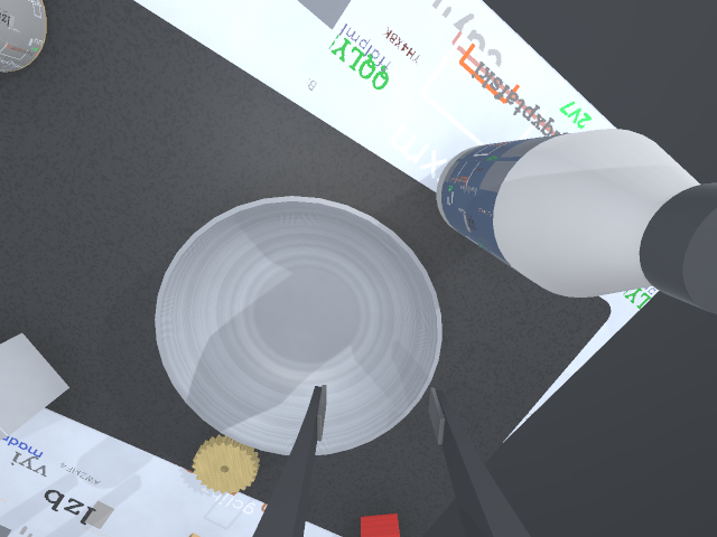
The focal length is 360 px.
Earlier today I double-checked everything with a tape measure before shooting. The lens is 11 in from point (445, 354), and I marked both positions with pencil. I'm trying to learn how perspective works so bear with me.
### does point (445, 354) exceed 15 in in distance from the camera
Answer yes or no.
no

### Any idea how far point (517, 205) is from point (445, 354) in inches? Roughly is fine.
7

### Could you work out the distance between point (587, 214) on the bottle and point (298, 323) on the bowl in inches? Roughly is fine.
8

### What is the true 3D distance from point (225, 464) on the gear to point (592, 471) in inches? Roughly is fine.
55

